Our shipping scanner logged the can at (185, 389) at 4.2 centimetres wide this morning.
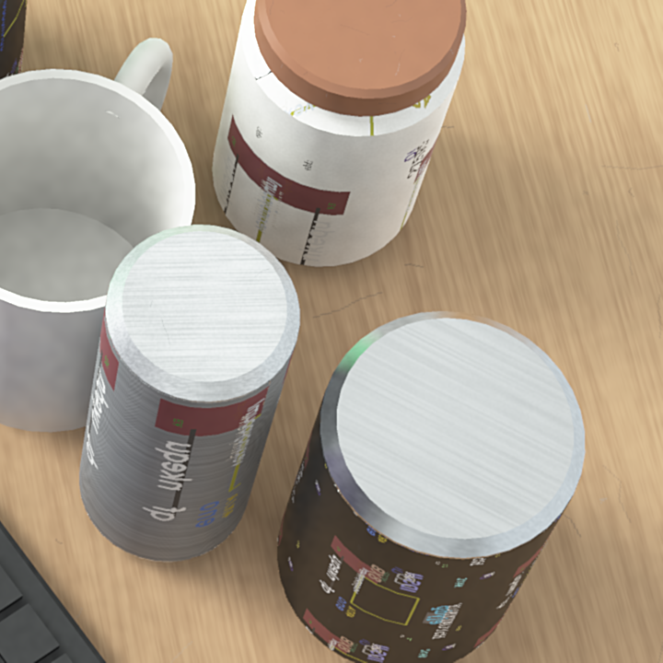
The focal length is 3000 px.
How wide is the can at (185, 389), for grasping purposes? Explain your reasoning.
Real size ≈ 4.2 cm, as given
Answer: 4.2 cm
